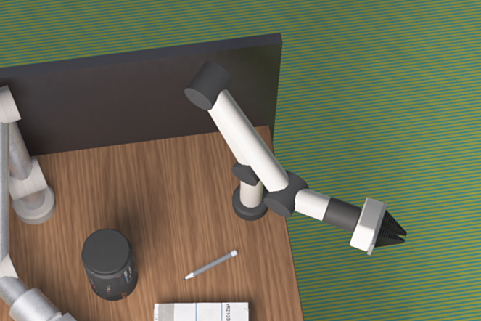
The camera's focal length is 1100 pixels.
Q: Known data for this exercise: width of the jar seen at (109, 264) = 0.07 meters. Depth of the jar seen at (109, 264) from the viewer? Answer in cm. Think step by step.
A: Actual size ≈ 7.0 cm (given)
Endpoints: (86, 272), (134, 256)
Size in the image = sqrt((134 - 86)^2 + (272 - 256)^2) = 51 px
Distance from the camera = focal length * actual size / size in the image = 1100 * 7.0 / 51 = 151.0 cm
